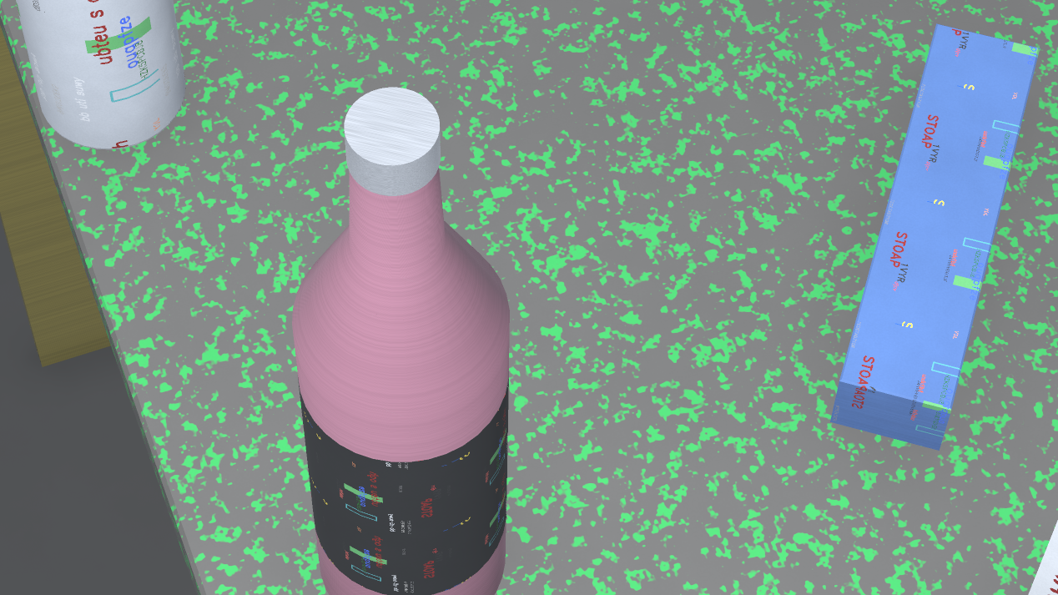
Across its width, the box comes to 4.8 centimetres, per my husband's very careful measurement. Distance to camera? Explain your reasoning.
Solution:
True size ≈ 4.8 cm (from the question)
Edges: (883, 222), (990, 249)
Apparent size = sqrt((990 - 883)^2 + (249 - 222)^2) = 110 px
Focal length ≈ 2710 px
Distance from the camera = focal length * true size / apparent size = 2710 * 4.8 / 110 = 118.3 cm
